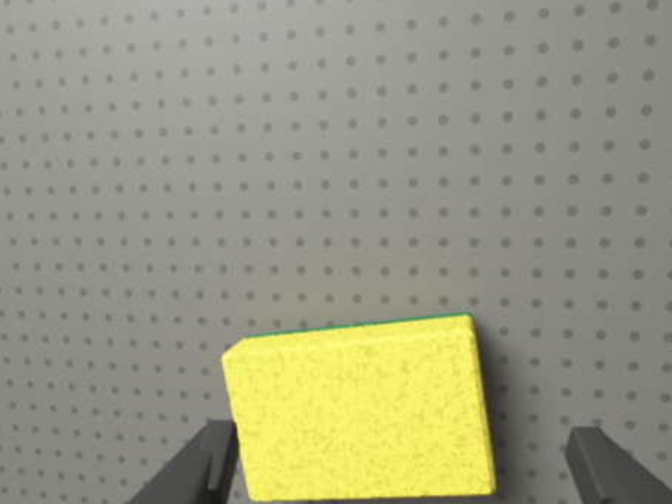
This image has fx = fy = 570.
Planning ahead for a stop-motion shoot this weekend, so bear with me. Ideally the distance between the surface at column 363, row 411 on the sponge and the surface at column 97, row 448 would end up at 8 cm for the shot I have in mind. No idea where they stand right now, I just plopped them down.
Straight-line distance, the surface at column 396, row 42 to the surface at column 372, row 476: 18.7 cm.
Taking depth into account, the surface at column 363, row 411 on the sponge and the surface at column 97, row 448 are 16.5 cm apart.
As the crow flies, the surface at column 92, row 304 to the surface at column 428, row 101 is 19.9 cm.
